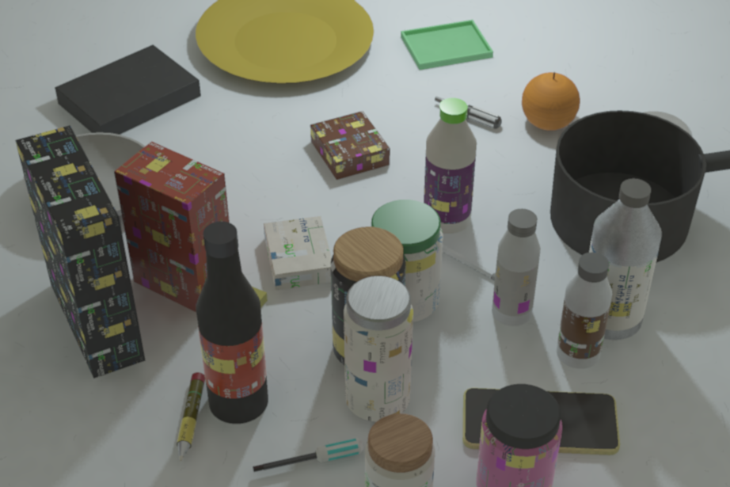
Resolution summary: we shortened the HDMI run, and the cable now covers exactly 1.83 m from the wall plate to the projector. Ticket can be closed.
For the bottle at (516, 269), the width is 0.04 m.
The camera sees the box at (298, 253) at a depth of 1.41 m.
